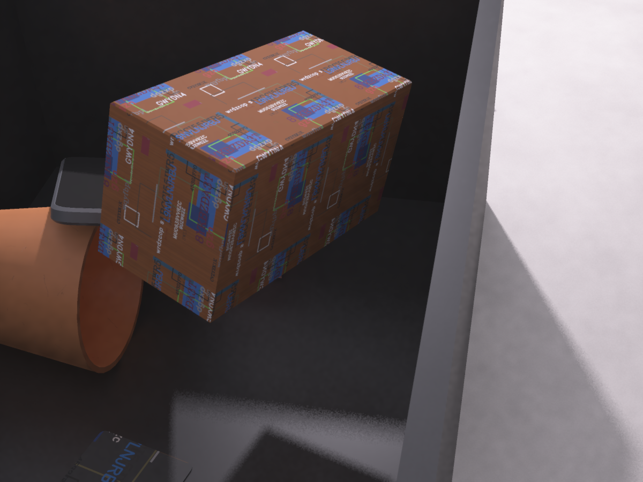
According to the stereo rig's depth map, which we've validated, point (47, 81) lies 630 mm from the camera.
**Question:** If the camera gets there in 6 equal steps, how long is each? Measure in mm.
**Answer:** 105

